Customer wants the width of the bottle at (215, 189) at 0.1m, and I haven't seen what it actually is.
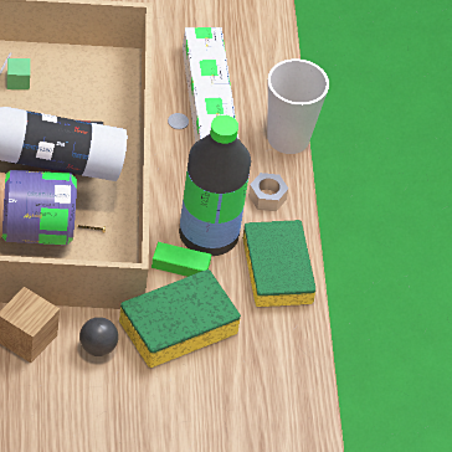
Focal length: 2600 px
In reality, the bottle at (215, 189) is 0.07m wide.
